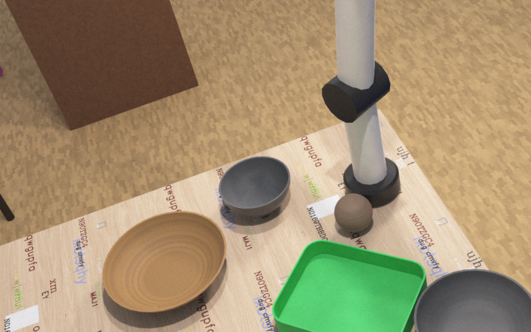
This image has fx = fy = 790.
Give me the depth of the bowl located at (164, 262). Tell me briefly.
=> The depth is 120.7cm.
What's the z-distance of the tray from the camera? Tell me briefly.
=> Depth: 109.4cm.
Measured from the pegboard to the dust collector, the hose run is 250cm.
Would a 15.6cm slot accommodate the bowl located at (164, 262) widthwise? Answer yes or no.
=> no
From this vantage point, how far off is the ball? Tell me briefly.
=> Estimated at 113.6cm.
